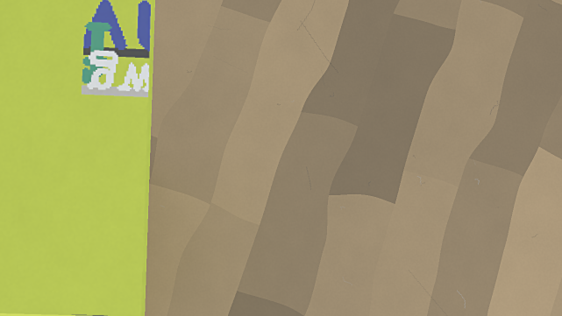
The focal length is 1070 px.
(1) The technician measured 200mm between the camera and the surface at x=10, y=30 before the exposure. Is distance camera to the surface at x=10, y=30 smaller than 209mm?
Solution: yes
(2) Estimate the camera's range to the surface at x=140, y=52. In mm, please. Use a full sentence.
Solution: The range from the camera to the surface at x=140, y=52 is 203mm.
